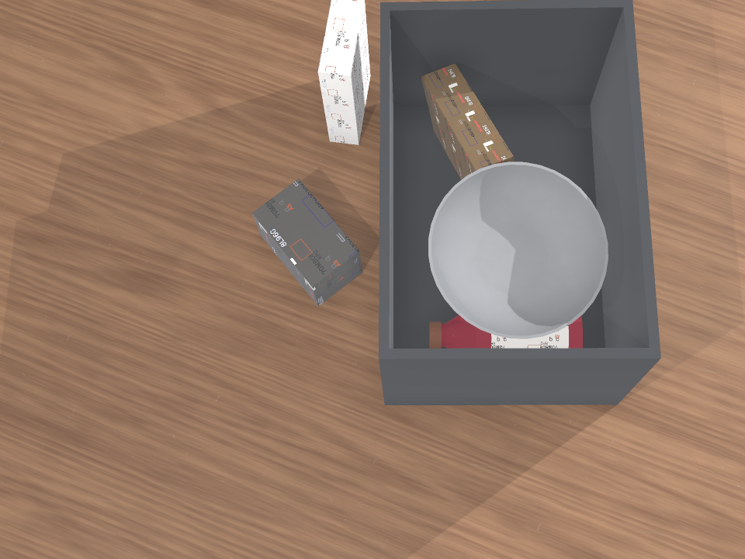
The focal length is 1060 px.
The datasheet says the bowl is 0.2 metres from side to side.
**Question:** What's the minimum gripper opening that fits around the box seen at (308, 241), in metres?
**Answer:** 0.086

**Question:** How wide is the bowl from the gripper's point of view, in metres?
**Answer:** 0.2

